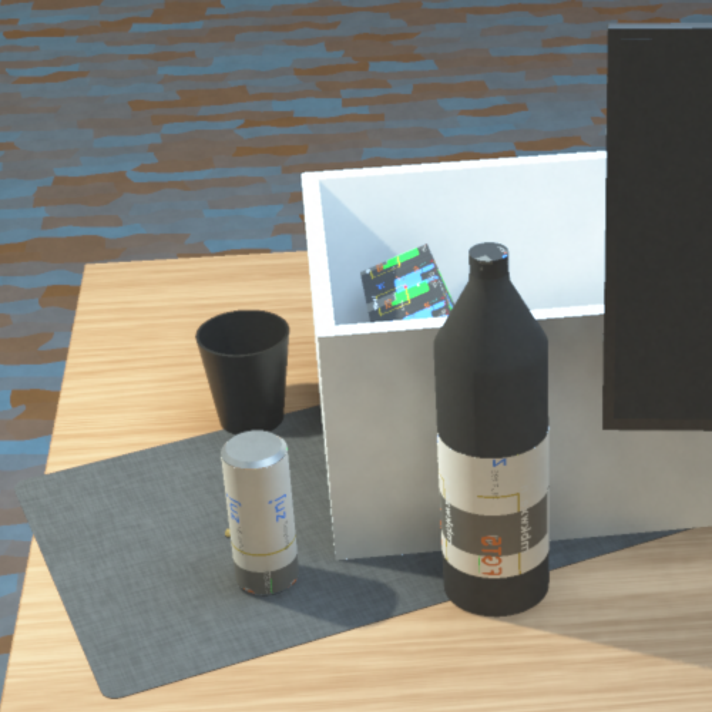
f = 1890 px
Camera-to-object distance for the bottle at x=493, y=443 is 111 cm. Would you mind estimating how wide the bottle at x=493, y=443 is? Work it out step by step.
Distance from the camera = 111.0 cm (given)
Edges: (437, 429), (546, 428)
Span in pixels = √((546 − 437)² + (429 − 428)²) = 109 px
Actual span = distance from the camera × span in pixels / focal length = 111.0 × 109 / 1890 = 6.4 cm
